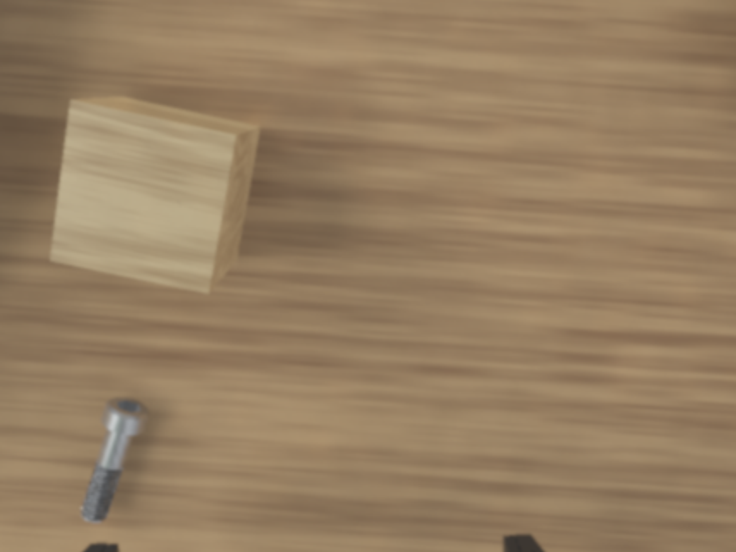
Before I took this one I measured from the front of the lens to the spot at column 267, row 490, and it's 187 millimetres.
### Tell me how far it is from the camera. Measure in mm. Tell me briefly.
It's 187 millimetres.

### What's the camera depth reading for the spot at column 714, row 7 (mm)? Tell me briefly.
It's 162 millimetres away.

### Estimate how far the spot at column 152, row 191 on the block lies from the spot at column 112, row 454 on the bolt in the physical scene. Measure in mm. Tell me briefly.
I get 65 millimetres.

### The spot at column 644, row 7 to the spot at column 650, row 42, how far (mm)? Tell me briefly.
It comes to 7 millimetres.

